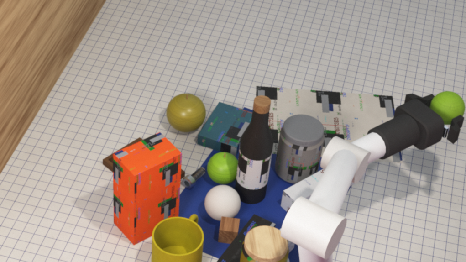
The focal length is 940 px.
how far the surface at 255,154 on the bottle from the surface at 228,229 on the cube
approx. 0.14 metres

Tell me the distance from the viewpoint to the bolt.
approx. 1.8 metres

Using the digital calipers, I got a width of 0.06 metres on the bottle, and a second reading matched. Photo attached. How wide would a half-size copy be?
0.03 metres

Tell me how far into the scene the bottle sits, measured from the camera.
approx. 1.74 metres

